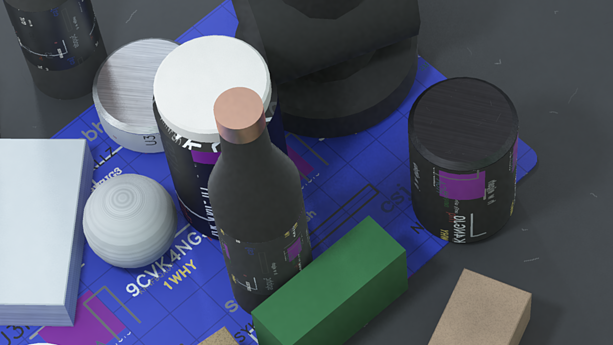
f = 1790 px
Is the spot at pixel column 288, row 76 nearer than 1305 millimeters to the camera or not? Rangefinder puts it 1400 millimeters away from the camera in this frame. No.
